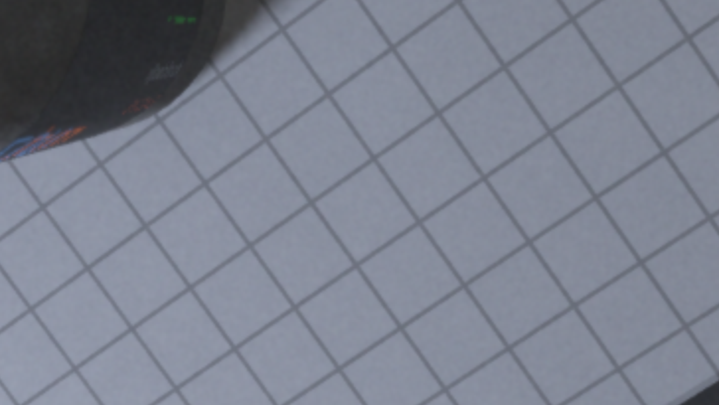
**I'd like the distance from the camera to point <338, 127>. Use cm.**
18.5 cm.

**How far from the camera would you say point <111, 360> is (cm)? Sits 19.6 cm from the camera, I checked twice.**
19.6 cm.

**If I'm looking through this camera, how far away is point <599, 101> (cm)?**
18 cm.

